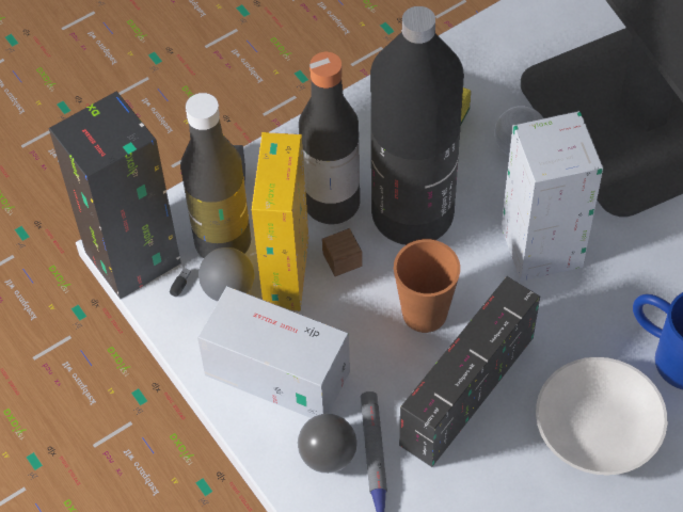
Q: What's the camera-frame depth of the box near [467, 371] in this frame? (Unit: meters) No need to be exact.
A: 1.5 m.
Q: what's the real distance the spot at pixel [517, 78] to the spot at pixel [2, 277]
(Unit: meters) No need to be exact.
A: 1 m.
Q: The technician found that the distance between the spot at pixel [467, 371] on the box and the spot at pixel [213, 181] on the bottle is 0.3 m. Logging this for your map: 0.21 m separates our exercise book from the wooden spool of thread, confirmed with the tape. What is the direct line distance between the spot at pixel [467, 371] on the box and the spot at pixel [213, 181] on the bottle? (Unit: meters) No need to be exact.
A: 0.3 m.
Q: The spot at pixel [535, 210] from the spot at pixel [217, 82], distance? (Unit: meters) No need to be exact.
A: 1.2 m.
